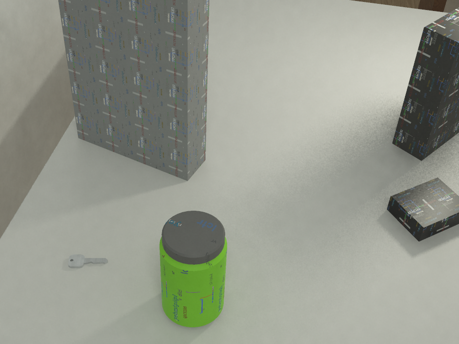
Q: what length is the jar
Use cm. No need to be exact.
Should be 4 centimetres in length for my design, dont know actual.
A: 14
